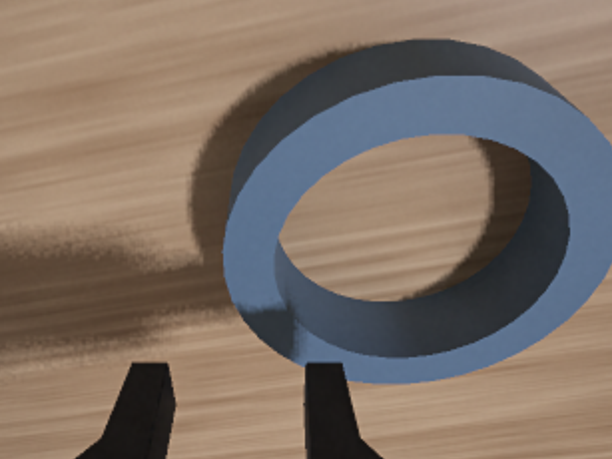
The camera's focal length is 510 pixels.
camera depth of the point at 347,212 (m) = 0.154
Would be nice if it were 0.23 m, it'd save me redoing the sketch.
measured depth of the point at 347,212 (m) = 0.154
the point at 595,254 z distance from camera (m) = 0.136
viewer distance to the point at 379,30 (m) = 0.122
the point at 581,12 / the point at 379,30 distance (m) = 0.047
